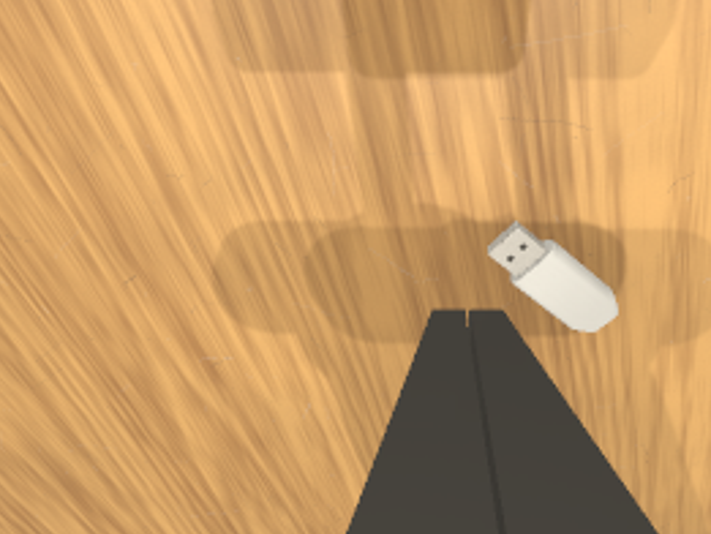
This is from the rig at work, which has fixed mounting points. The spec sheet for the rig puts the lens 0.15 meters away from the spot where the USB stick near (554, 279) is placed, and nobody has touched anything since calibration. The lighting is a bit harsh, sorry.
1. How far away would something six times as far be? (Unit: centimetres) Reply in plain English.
Going by the figure you gave, it's 90 cm.
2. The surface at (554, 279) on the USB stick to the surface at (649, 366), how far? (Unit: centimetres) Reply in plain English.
6 cm
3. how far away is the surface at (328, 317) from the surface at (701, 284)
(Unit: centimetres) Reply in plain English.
12 cm
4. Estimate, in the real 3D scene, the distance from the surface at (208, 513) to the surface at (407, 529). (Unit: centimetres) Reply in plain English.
21.7 cm
